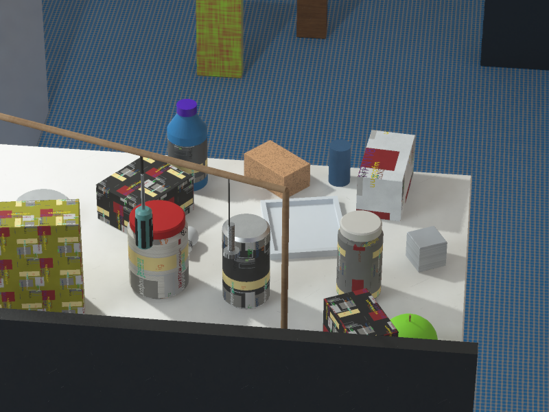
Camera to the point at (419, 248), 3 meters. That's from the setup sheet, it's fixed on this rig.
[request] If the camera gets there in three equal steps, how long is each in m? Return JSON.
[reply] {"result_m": 1}
